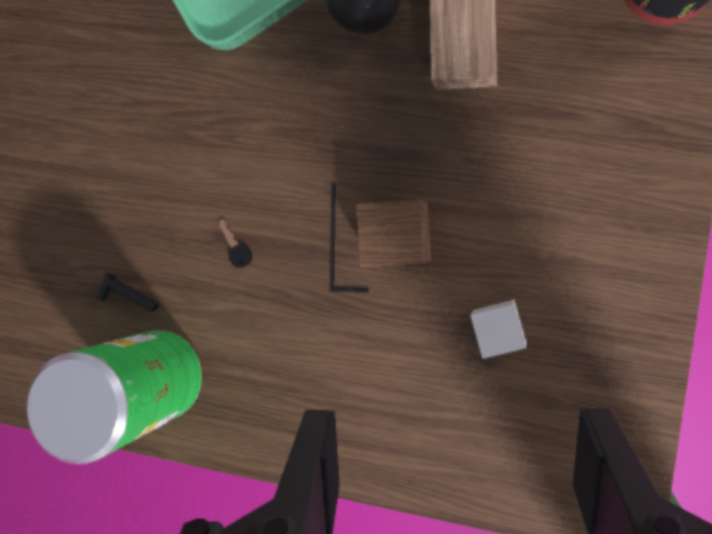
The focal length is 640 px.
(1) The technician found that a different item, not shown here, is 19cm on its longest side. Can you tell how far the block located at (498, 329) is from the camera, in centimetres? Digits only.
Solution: 45.2
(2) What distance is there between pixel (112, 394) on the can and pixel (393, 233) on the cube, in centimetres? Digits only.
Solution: 21.4
